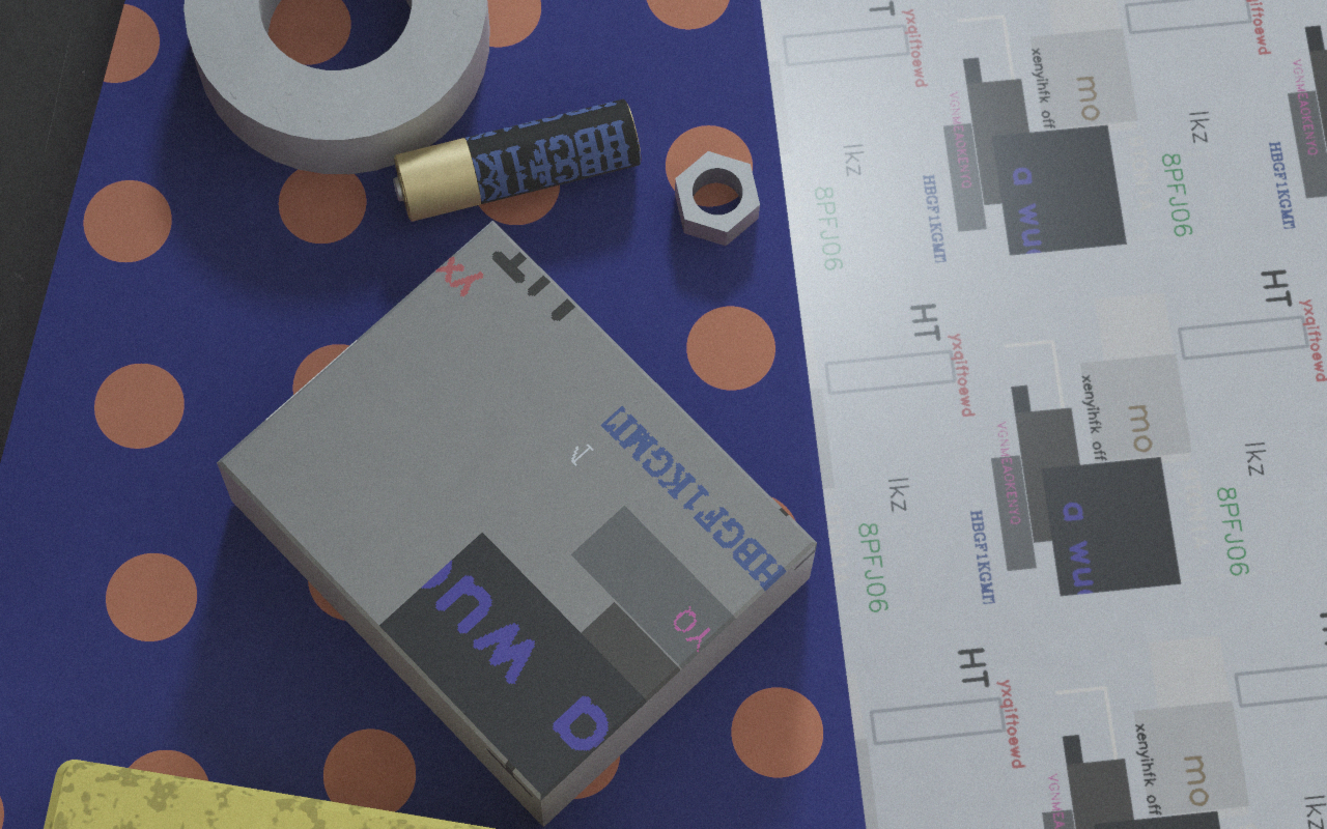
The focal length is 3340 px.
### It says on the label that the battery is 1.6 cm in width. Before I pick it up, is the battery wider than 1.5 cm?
Yes

